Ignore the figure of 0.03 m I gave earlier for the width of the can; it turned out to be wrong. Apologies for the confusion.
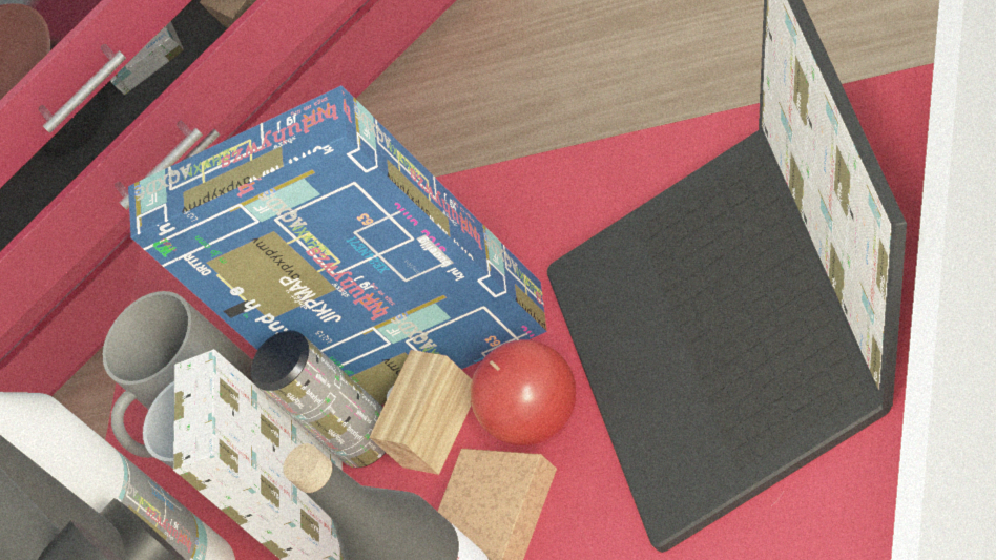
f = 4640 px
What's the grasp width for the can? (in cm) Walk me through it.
Distance ≈ 357.6 cm
Opposite edges: (300, 424), (345, 374)
Apparent size = √((345 - 300)² + (424 - 374)²) = 67 px
Actual size = distance · apparent size / focal length = 357.6 · 67 / 4640 = 5.2 cm
